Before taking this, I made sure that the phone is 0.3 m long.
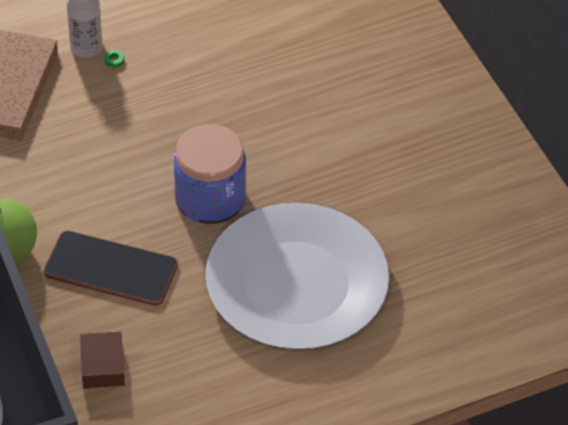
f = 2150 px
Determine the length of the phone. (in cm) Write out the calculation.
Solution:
Physical size = 30.0 cm (given)
There's nothing to calculate: the length is 30.0 cm.
